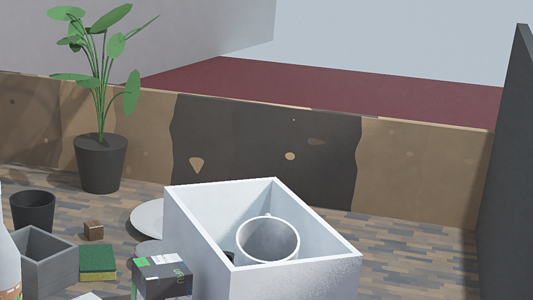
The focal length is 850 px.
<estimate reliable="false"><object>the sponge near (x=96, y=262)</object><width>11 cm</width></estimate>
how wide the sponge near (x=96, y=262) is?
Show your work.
Depth ≈ 155.8 cm
Edges: (79, 263), (114, 262)
Apparent size = sqrt((114 - 79)^2 + (263 - 262)^2) = 35 px
Real size = depth * apparent size / focal length = 155.8 * 35 / 850 = 6.4 cm
